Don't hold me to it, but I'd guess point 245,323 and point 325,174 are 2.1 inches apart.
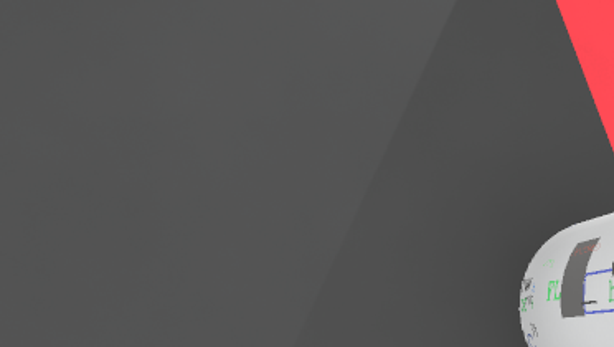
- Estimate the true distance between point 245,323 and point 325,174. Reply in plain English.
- Roughly 1.9 inches in a straight line.
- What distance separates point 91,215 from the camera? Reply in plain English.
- 9.9 inches or so.
